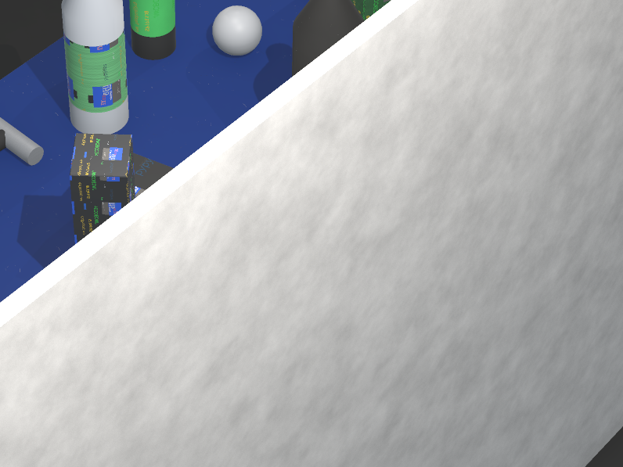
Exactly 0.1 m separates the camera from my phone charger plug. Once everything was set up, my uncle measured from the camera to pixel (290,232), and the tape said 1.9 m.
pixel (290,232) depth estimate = 1.9 m
